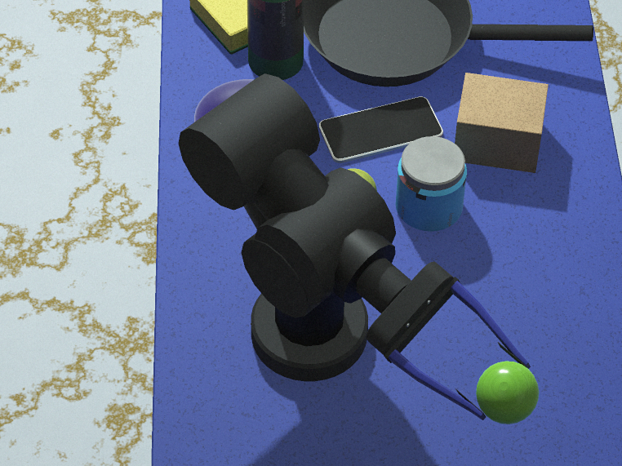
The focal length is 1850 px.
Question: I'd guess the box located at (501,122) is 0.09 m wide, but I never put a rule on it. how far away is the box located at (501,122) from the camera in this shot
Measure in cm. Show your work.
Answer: Real size: about 11.0 cm
Edge pixels: (458, 116), (542, 128)
Apparent size = sqrt((542 - 458)^2 + (128 - 116)^2) = 85 px
Distance from the camera = focal length * real size / apparent size = 1850 * 11.0 / 85 = 239.4 cm
